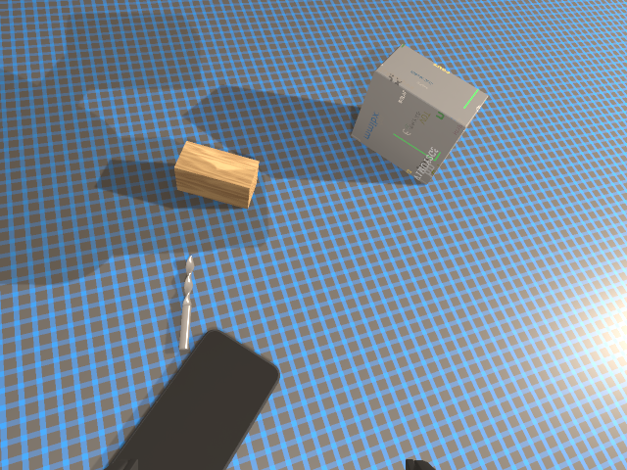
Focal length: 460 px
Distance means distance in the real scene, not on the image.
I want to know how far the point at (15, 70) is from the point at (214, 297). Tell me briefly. I'd say 0.339 meters.
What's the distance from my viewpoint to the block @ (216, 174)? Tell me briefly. The depth is 0.432 meters.
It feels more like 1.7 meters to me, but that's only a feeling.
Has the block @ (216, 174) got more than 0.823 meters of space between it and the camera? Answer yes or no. No.
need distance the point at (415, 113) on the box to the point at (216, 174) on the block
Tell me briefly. Just about 0.205 meters.
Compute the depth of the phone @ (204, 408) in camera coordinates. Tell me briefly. 0.361 meters from the camera.
